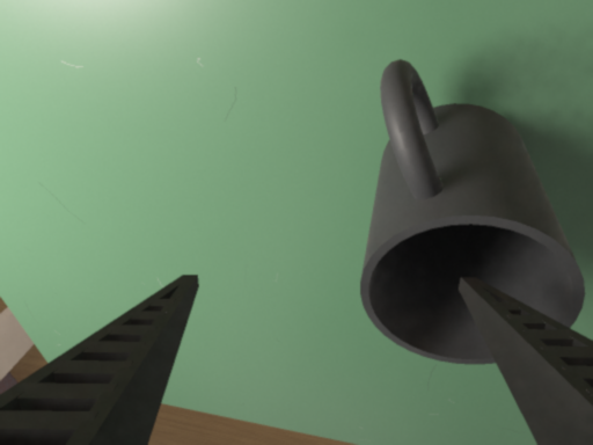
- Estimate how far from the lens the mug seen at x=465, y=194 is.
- It's 12.5 cm away.
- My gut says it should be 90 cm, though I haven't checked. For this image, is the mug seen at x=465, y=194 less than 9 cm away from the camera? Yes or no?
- No
